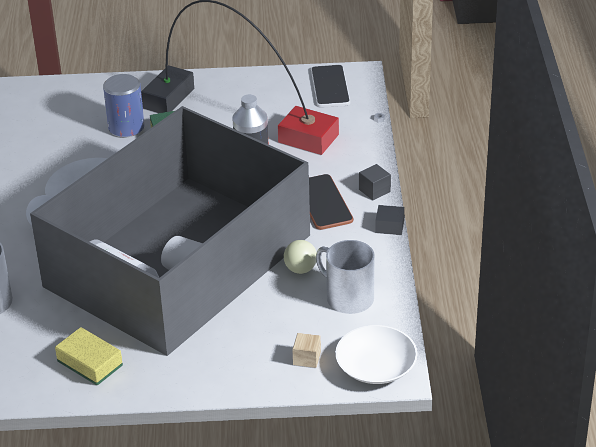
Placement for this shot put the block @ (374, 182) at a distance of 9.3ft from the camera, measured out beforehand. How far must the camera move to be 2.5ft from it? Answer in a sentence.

It works out to 6.8ft.

